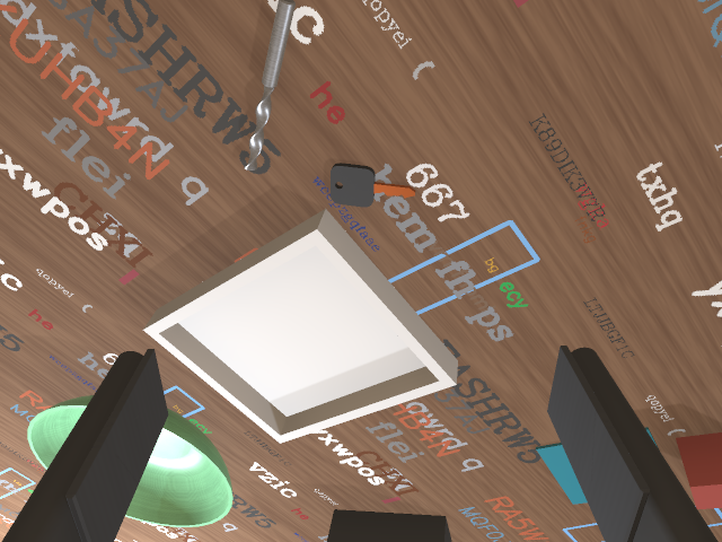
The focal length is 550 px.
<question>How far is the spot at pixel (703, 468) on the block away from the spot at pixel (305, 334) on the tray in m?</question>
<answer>approx. 0.256 m</answer>
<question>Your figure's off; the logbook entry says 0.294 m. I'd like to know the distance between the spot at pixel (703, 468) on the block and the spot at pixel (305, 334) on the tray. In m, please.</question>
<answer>0.294 m</answer>
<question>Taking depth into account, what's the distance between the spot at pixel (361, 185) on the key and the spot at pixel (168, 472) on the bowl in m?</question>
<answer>approx. 0.406 m</answer>
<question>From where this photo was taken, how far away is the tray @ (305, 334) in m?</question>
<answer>approx. 0.407 m</answer>
